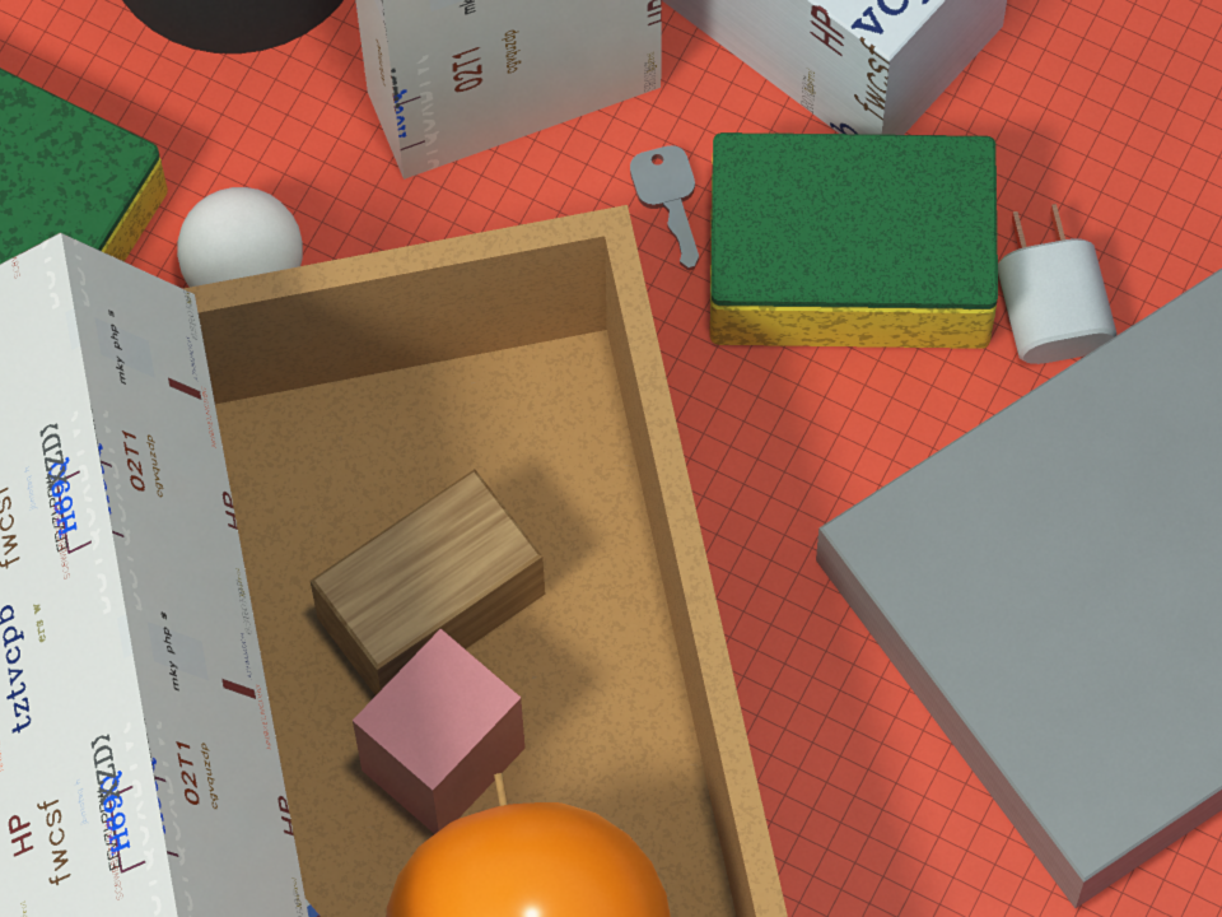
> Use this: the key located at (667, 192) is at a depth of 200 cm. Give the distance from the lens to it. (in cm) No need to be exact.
200 cm
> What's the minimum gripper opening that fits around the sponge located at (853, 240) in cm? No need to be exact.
12 cm
